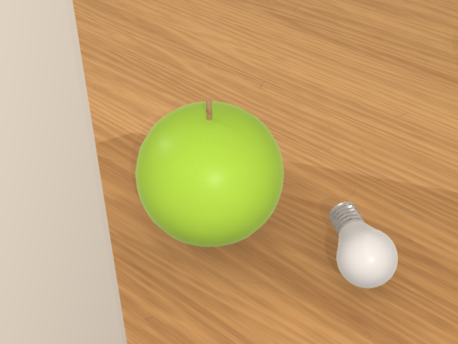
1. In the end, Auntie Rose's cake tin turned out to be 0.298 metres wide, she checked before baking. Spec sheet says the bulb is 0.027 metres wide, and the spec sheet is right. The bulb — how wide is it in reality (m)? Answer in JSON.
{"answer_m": 0.027}
